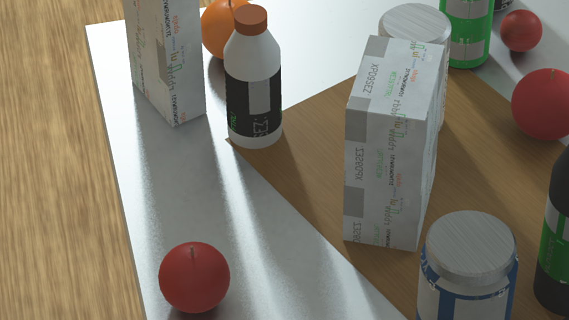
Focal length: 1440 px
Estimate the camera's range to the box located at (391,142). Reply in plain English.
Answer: Somewhere near 46.4 inches.
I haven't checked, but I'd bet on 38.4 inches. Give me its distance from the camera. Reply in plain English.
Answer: Maybe 46.4 inches.
